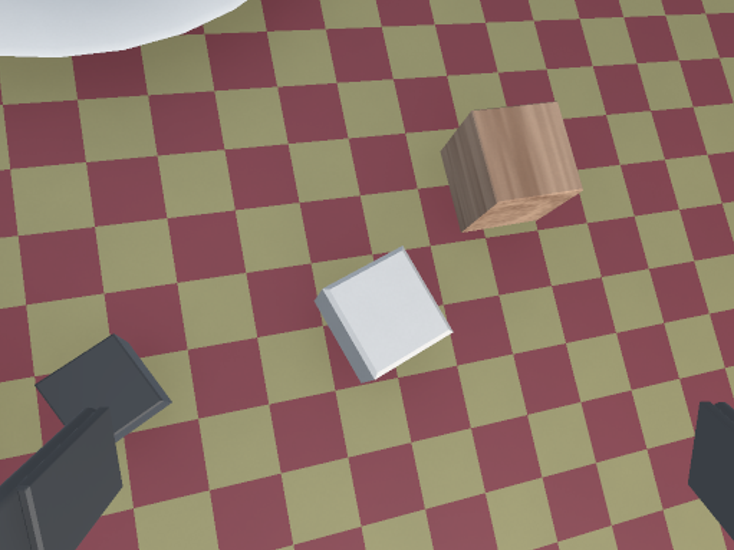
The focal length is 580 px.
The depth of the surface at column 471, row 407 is 0.189 metres.
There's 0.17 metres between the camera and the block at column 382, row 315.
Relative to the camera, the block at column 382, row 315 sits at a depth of 0.17 metres.
